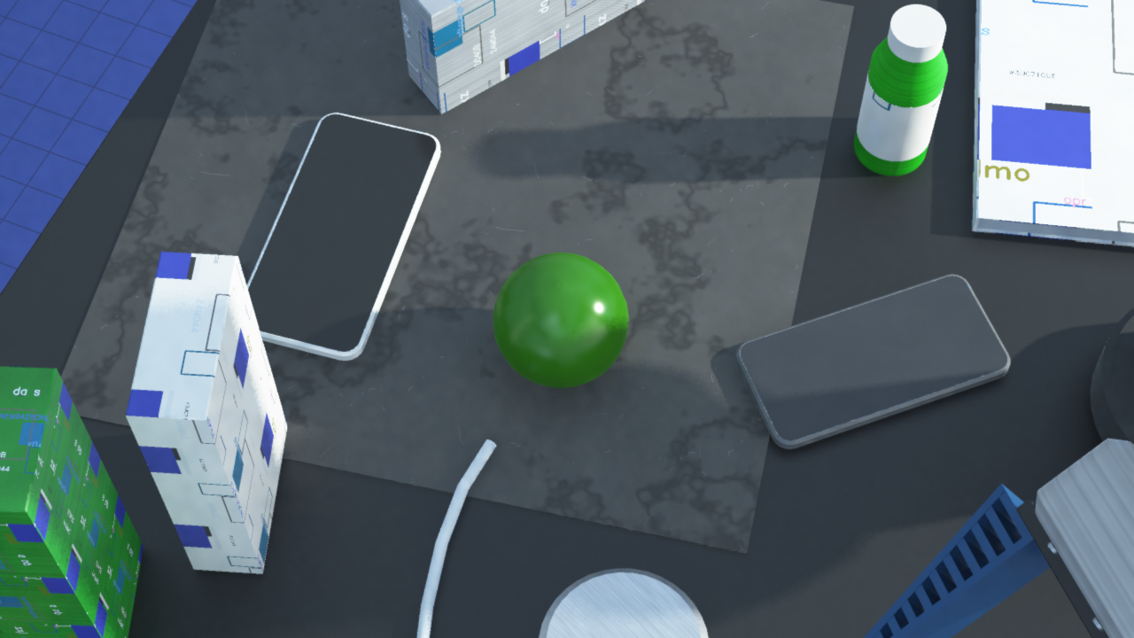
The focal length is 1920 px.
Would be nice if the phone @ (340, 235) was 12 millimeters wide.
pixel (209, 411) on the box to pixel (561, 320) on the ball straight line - 216 millimeters
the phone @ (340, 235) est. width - 77 millimeters
